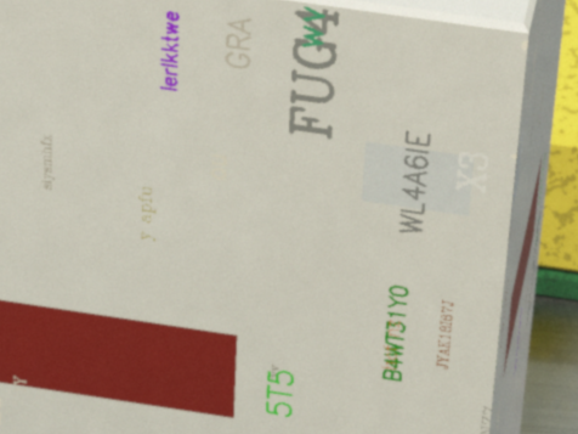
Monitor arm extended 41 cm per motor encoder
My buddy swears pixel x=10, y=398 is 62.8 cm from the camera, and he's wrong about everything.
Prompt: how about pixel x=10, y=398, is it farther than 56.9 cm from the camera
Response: No.

